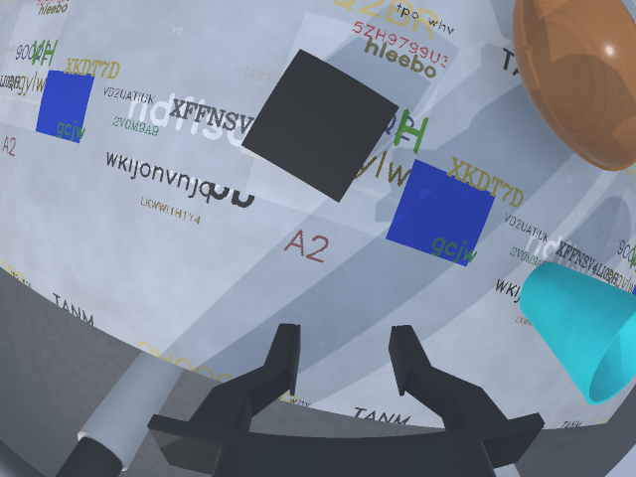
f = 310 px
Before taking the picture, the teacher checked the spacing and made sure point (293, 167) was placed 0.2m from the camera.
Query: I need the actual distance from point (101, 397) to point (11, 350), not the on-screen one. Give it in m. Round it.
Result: 1.29
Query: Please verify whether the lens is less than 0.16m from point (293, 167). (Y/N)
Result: N
